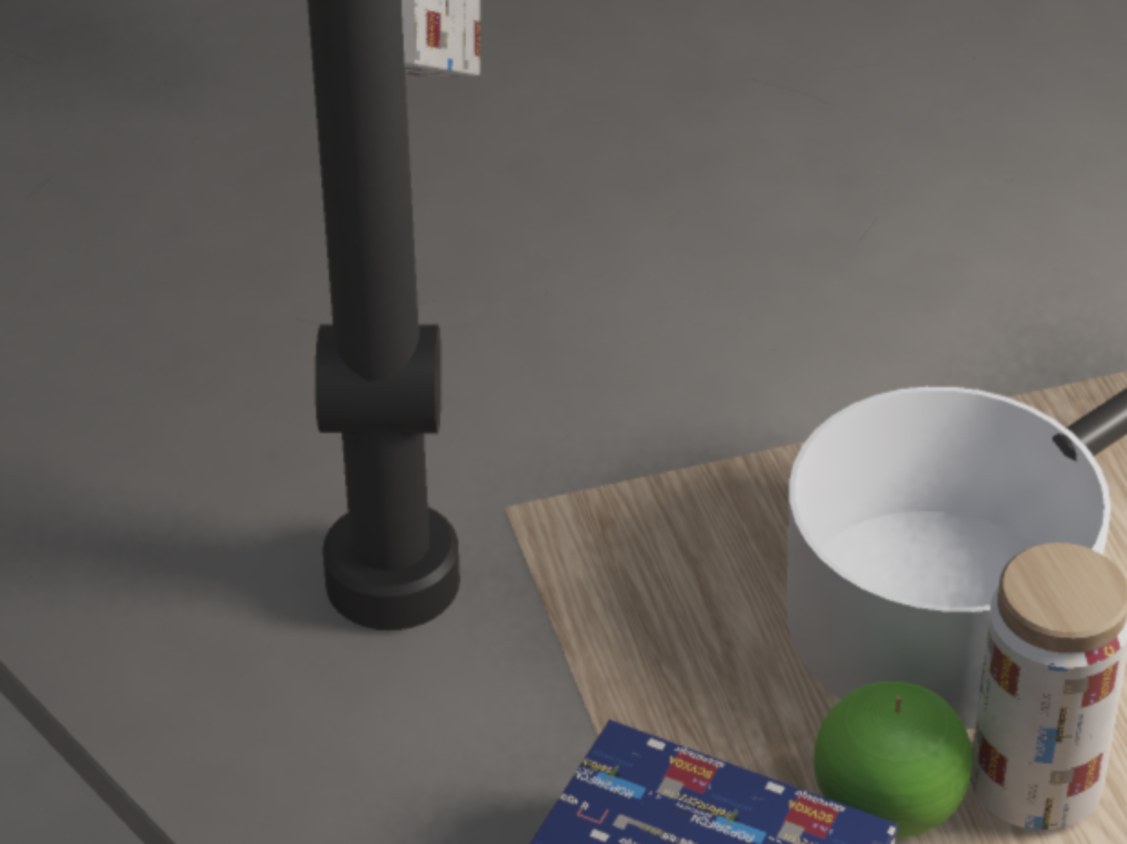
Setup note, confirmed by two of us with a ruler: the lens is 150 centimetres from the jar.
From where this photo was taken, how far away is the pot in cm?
174 centimetres
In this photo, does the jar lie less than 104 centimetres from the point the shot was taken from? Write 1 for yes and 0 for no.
0
